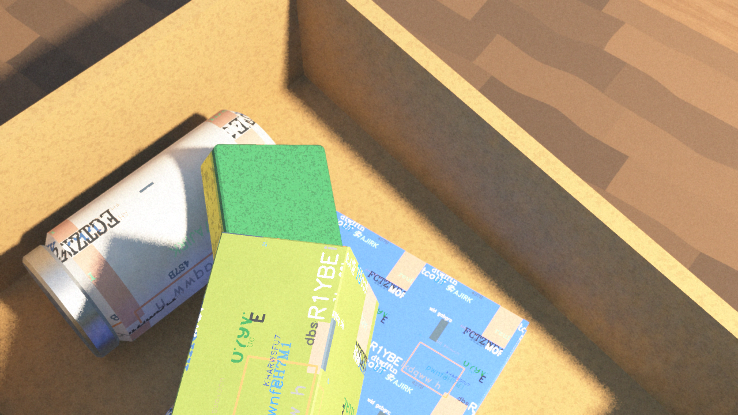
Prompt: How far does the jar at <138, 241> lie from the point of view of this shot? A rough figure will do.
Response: approximately 54 cm

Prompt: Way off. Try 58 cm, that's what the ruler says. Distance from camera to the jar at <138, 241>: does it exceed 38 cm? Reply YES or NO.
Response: YES

